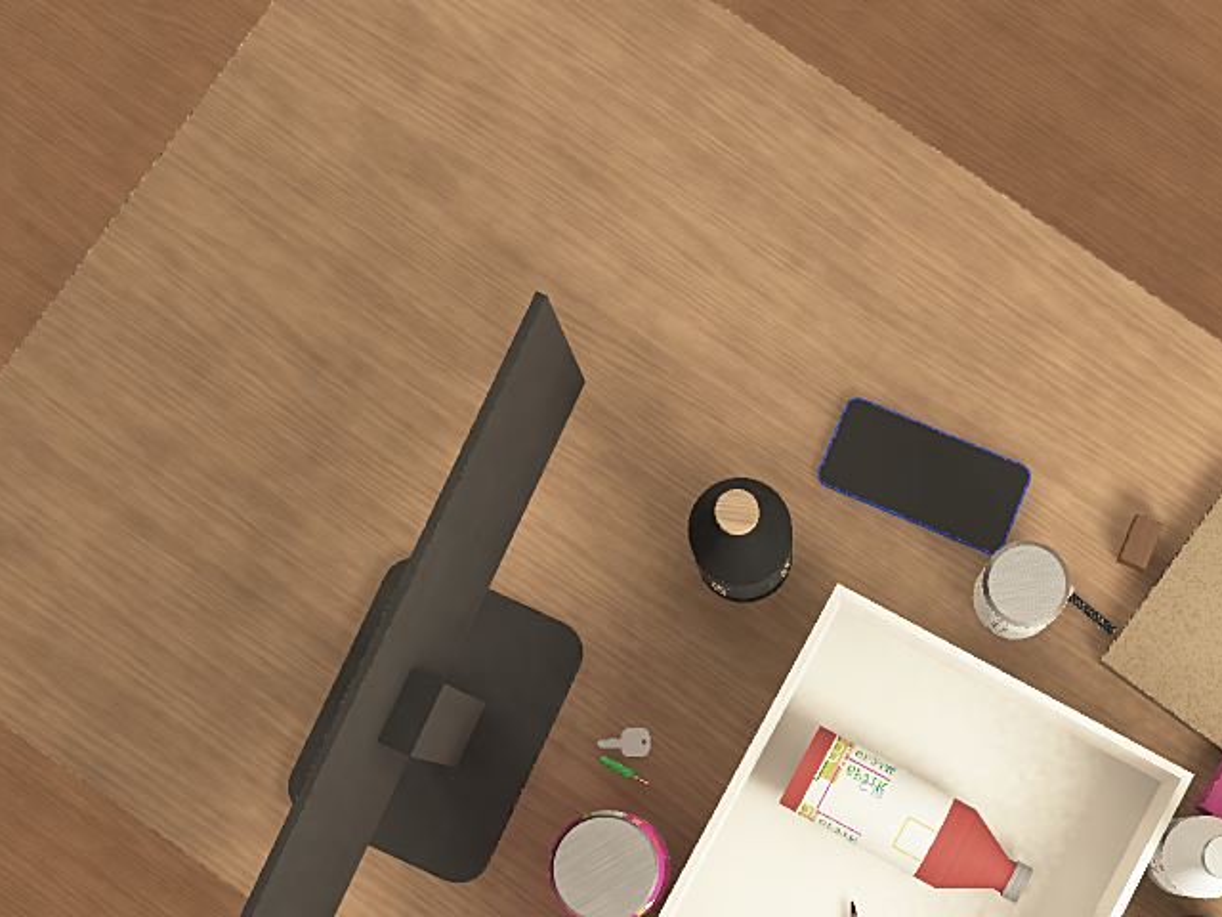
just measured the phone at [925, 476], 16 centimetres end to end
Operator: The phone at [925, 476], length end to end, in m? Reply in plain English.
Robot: The overall length of the phone at [925, 476] works out to 0.16 m.
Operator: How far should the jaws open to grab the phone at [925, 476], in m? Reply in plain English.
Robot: Edge to edge, the phone at [925, 476] spans 0.08 m.
